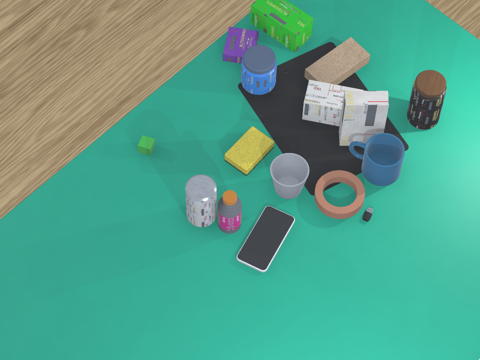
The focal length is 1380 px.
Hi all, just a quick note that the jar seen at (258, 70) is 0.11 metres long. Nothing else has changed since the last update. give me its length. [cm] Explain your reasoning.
Actual span ≈ 11.0 cm (your figure)
Answer: 11.0 cm
